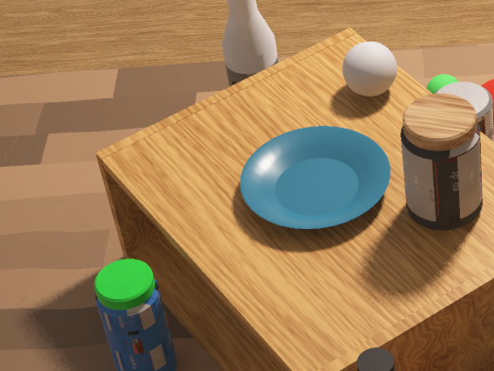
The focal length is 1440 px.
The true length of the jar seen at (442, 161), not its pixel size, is 0.13 m.
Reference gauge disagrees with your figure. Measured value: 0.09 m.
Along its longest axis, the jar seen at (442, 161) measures 0.09 m.
